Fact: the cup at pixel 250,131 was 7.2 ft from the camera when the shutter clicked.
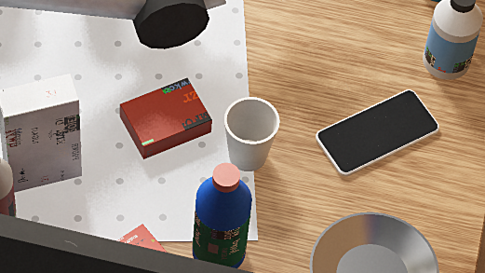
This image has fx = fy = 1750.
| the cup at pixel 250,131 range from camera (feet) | 7.2 |
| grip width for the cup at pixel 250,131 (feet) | 0.2 |
